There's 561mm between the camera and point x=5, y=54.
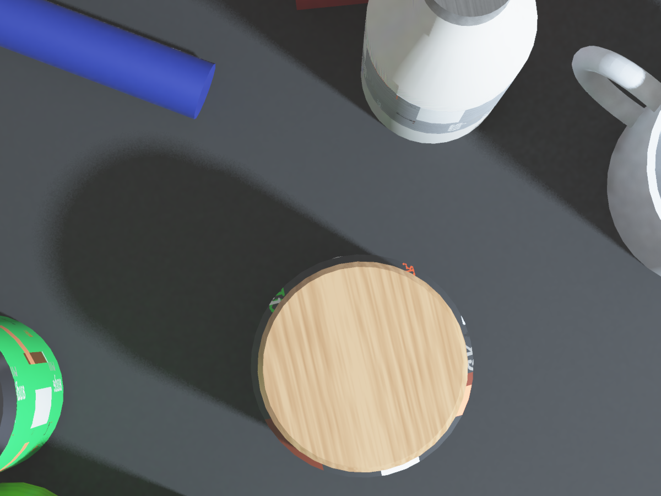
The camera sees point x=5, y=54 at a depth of 561mm.
